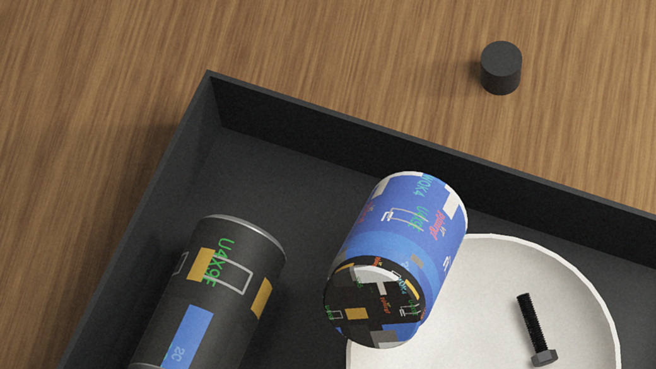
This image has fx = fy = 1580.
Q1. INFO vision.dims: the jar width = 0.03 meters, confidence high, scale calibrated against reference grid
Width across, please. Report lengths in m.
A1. 0.03

